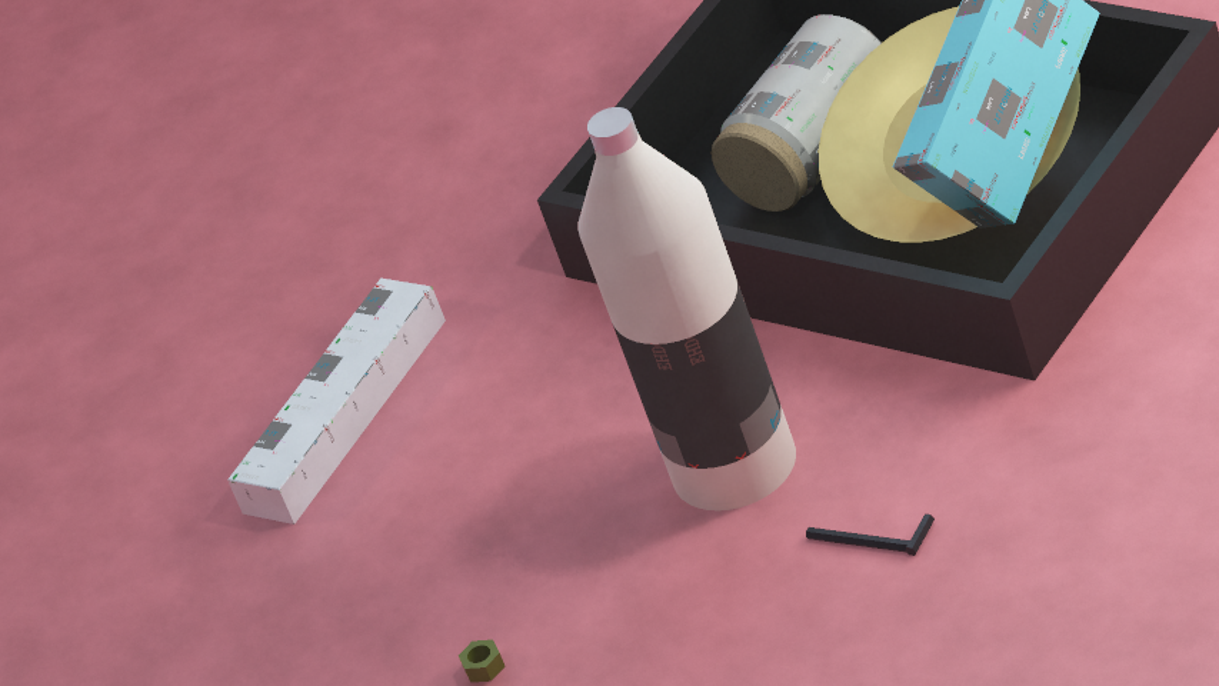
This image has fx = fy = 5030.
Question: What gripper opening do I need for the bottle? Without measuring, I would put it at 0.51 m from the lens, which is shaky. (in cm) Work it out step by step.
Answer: Depth: about 332.9 cm
Edges: (615, 329), (738, 284)
Span in pixels = sqrt((738 - 615)^2 + (329 - 284)^2) = 131 px
Physical span = depth * span in pixels / focal length = 332.9 * 131 / 5030 = 8.7 cm
